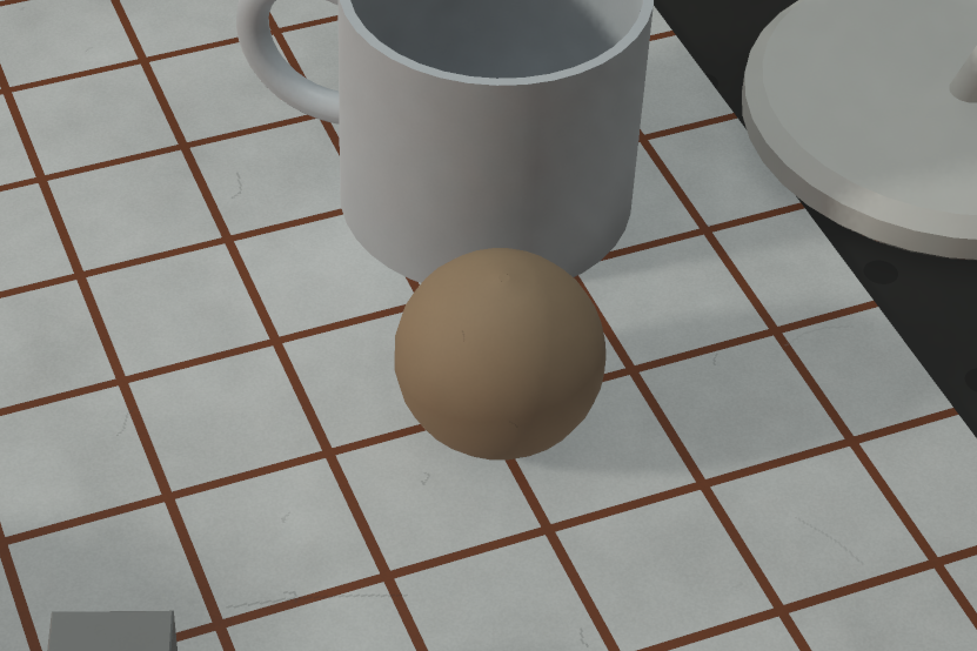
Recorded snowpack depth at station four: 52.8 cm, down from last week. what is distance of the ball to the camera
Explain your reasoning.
Actual span ≈ 5.5 cm
Opposite edges: (395, 354), (606, 354)
Apparent span = 606 - 395 = 211 px
Focal length ≈ 2270 px
Depth = focal length × actual span / apparent span = 2270 × 5.5 / 211 = 59.2 cm
